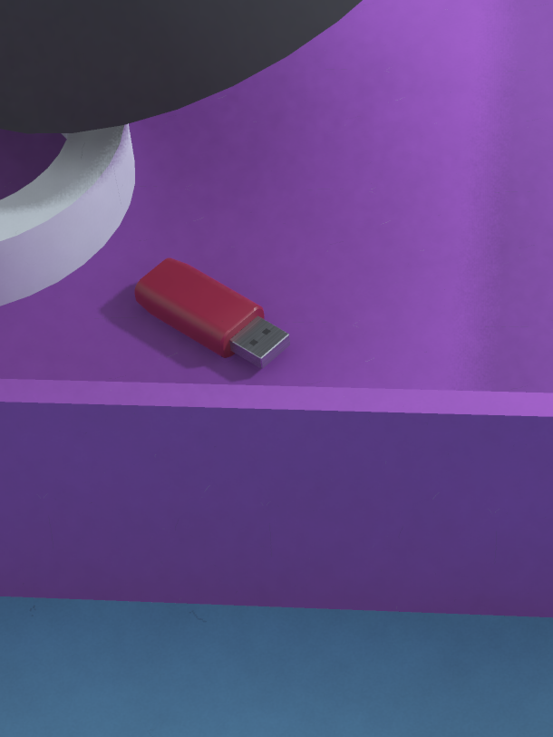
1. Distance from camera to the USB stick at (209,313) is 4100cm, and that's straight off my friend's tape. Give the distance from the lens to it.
That 4100cm doesn't fit this picture. I'd estimate 69cm.
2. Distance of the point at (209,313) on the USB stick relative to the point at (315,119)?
9.7cm
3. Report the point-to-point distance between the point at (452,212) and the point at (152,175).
9.3cm
